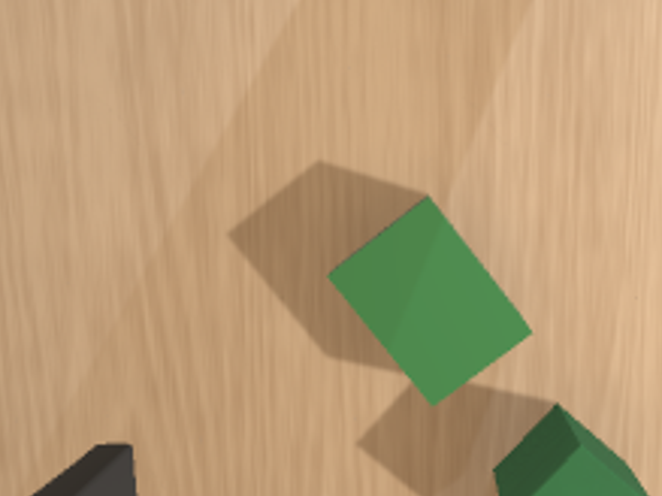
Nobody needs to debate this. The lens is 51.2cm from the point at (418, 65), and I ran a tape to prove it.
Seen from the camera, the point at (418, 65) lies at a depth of 51.2cm.
